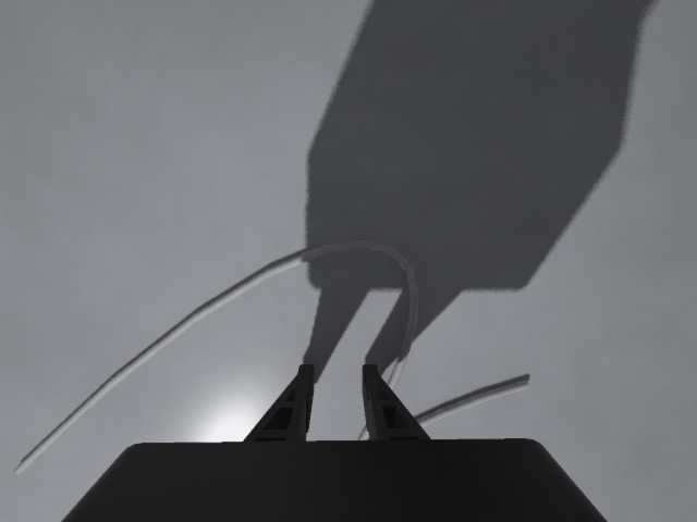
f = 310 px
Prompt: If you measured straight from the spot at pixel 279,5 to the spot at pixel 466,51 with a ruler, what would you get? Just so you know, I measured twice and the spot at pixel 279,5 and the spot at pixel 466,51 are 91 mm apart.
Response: 91 mm.

